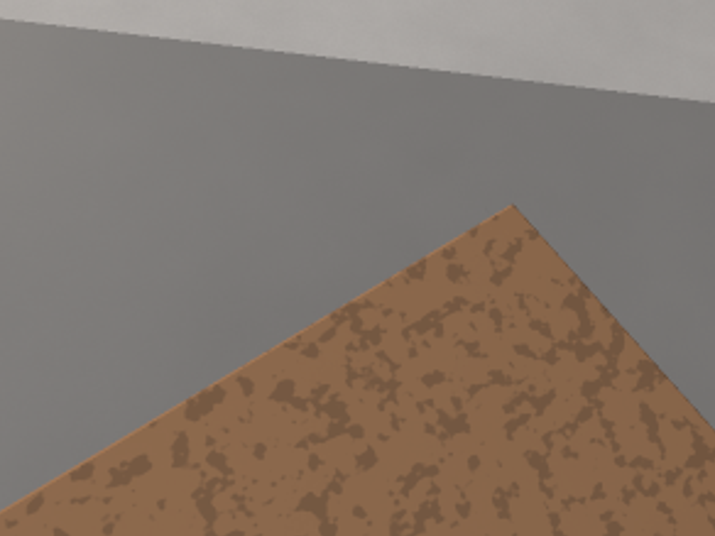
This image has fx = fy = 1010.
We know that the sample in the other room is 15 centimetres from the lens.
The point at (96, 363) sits 22.2 centimetres from the camera.
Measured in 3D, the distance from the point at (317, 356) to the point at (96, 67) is 10 centimetres.
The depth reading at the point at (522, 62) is 27.7 centimetres.
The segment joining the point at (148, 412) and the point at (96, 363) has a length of 1.5 centimetres.
